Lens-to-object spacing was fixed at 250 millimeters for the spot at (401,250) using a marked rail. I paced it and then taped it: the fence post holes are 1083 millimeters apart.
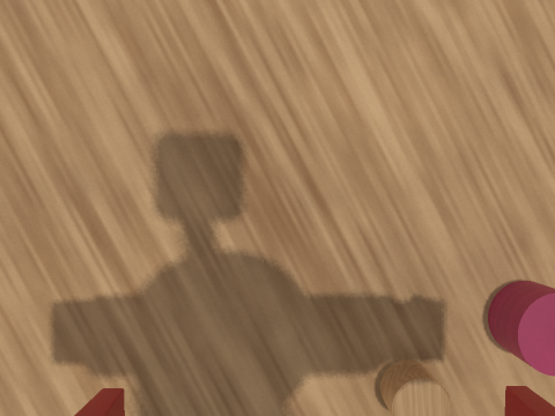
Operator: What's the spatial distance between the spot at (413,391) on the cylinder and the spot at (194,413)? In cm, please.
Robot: Approx. 11.2 centimeters.
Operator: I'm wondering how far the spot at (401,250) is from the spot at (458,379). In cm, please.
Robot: Approx. 7.5 centimeters.
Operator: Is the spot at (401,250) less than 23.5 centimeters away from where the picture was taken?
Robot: No.
